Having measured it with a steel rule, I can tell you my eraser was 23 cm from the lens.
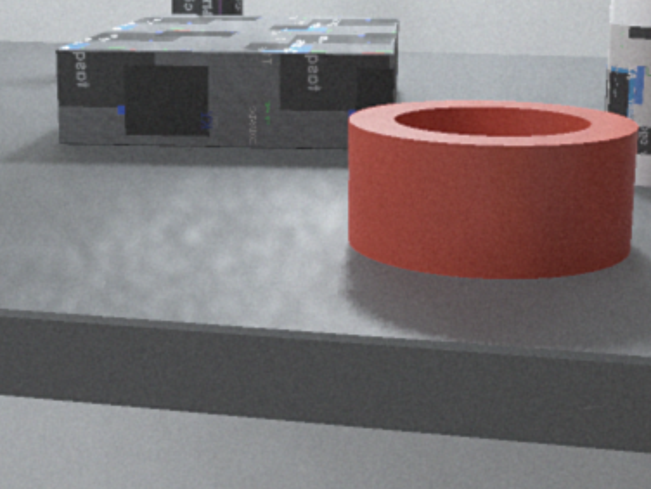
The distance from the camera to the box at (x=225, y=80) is 69 cm.
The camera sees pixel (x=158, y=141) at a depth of 70 cm.
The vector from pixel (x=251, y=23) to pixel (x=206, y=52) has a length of 19 cm.
